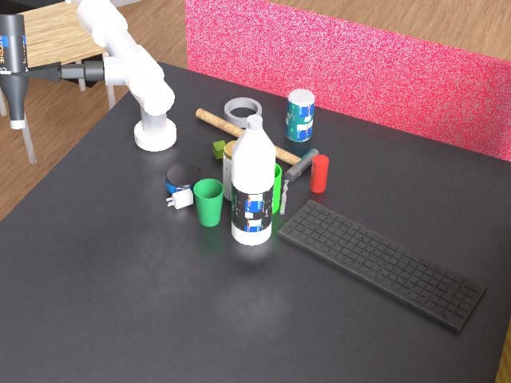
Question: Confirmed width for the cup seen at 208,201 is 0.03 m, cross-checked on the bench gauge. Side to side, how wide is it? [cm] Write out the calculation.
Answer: Real size ≈ 3.0 cm, as given
Answer: 3.0 cm
